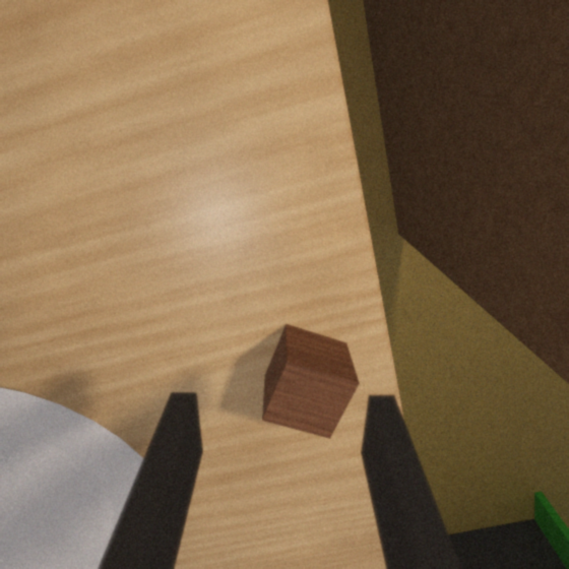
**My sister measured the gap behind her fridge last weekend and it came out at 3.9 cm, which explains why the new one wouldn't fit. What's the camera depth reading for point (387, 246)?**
Roughly 115 cm from the viewpoint.

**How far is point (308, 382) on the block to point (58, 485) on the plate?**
20 cm or so.

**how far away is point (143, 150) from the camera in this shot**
Looks like 17 cm.

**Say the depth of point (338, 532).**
About 28 cm.

